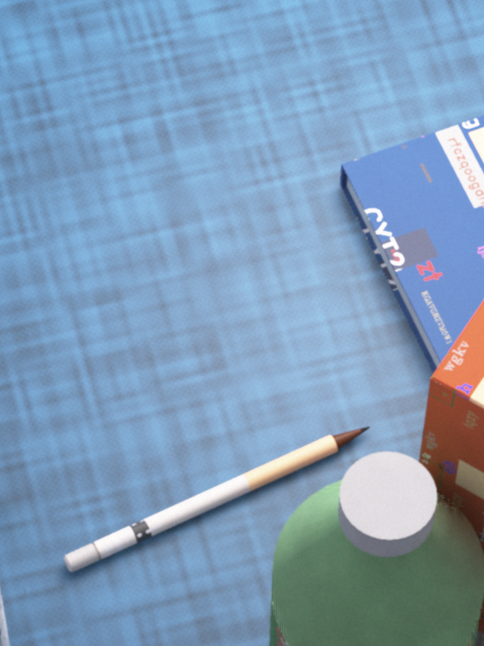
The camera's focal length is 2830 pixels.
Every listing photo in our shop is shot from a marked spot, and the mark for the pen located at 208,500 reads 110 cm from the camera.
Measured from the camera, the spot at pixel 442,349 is 112.2 cm away.
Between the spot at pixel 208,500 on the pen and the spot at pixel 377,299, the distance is 11.6 cm.
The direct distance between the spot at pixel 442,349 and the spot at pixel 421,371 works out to 1.8 cm.
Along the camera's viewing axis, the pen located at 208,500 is 110 cm out.
